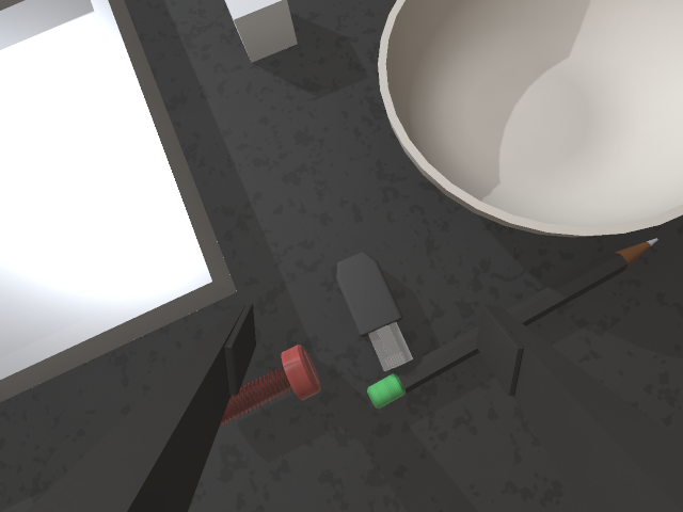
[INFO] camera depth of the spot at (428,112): 0.163 m
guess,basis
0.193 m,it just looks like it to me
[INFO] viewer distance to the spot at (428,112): 0.163 m
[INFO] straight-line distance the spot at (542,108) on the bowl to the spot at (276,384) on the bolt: 0.161 m
